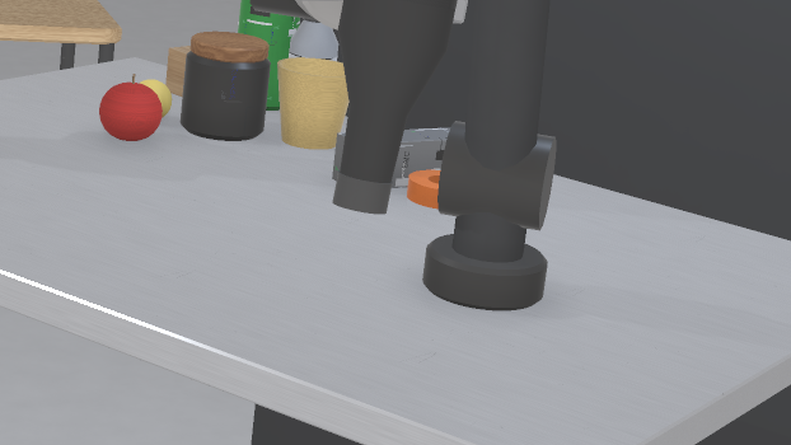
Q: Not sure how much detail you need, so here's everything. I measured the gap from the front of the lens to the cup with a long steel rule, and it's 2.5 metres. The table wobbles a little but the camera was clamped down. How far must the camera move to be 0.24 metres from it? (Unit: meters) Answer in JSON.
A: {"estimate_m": 2.26}
